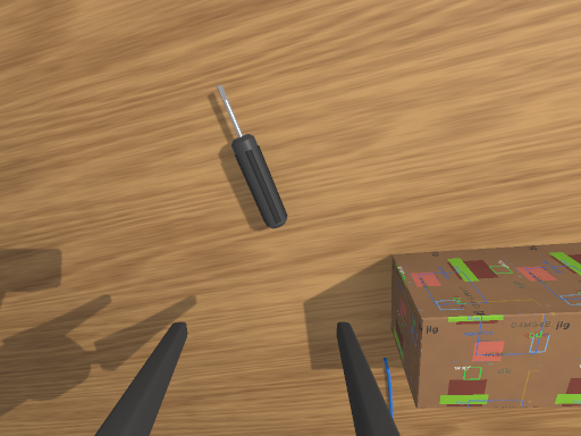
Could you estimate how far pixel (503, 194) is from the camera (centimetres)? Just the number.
23

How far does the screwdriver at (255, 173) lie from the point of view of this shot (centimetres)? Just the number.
22

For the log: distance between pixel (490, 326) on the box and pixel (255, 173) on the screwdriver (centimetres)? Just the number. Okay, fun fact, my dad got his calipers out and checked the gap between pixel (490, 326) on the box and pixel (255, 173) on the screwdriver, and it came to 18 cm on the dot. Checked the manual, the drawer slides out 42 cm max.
18

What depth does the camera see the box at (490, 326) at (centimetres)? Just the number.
18

